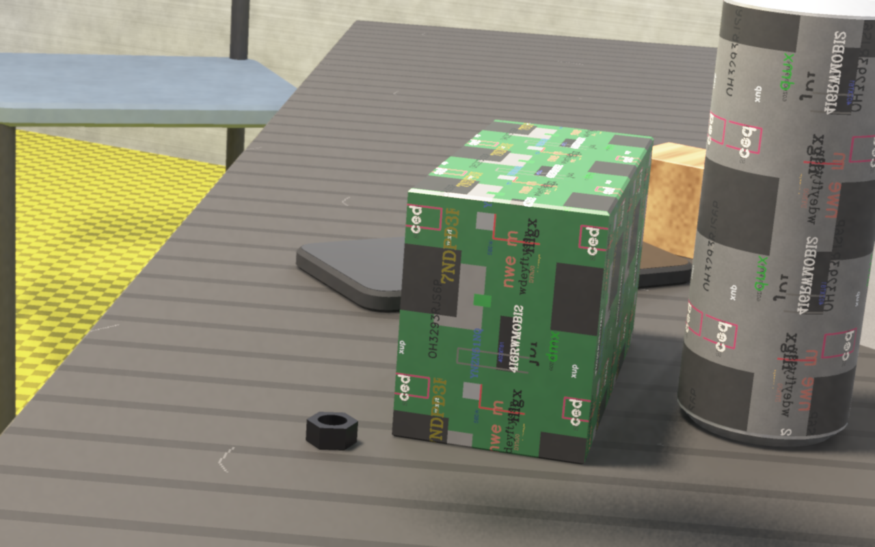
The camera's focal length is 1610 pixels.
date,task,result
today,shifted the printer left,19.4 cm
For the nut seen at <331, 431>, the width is 1.4 cm.
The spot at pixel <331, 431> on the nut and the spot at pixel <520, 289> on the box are 6.7 cm apart.
